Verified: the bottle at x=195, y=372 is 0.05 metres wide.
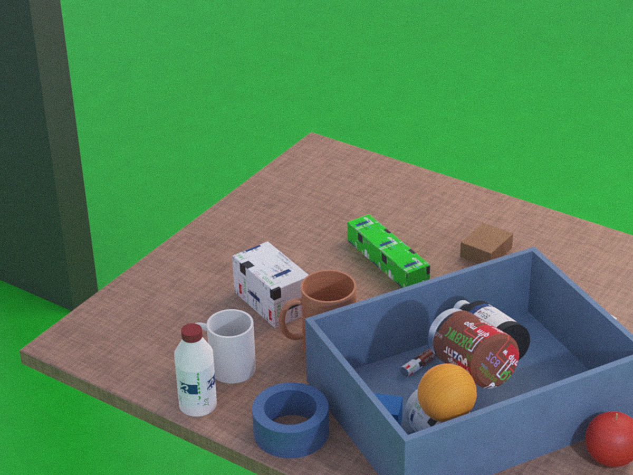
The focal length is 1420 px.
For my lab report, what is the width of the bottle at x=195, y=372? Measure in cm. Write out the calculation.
Real size ≈ 5.0 cm (your figure)
No estimate is needed, so the answer is 5.0 cm.
